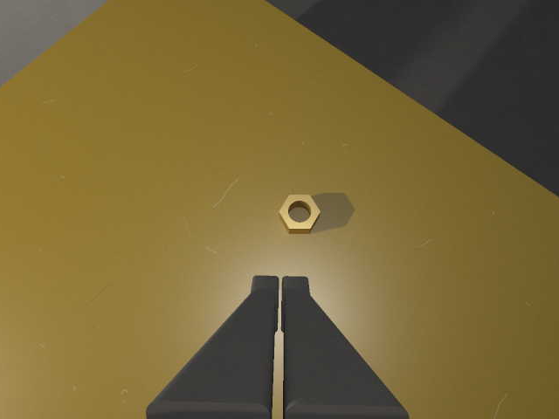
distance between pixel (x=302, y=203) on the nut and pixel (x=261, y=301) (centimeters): 28.3
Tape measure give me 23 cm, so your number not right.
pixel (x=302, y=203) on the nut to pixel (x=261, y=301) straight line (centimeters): 23
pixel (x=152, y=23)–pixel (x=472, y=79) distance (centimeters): 77.5
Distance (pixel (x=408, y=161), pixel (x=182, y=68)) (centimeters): 20.5
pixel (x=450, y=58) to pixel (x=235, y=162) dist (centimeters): 80
